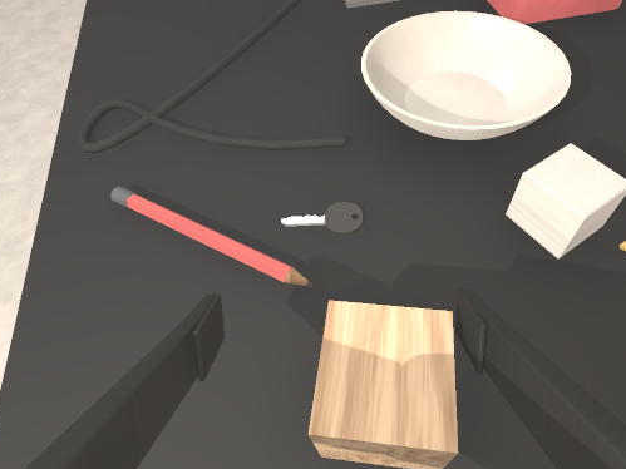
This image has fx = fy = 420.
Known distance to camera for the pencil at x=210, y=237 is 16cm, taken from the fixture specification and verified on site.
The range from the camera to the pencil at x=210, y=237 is 16cm.
